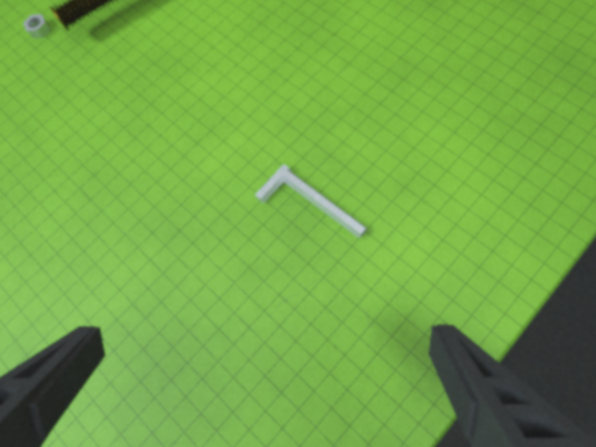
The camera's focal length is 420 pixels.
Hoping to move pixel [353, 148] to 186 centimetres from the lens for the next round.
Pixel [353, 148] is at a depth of 23 centimetres.
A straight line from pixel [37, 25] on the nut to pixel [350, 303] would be 27 centimetres long.
